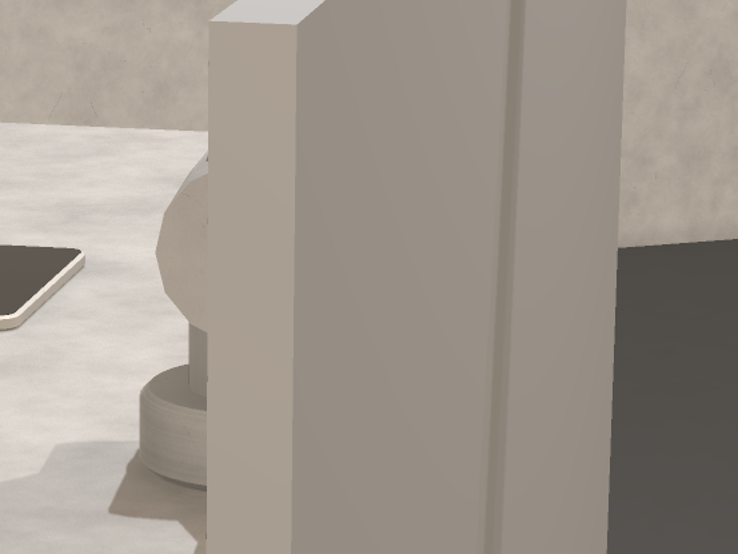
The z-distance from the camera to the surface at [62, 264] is 1626 mm.
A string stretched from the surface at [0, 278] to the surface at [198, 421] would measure 370 mm.
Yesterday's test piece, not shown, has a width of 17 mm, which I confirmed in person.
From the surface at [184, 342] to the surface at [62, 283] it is 133 mm.
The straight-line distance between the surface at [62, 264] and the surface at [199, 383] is 367 mm.
